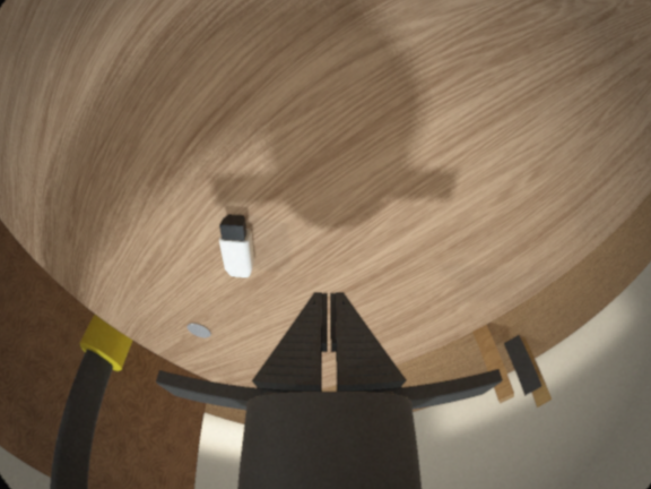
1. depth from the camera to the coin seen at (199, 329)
21.7 centimeters.
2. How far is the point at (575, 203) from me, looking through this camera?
13.6 centimeters.
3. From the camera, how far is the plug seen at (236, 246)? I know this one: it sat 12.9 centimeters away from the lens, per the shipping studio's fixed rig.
12.9 centimeters.
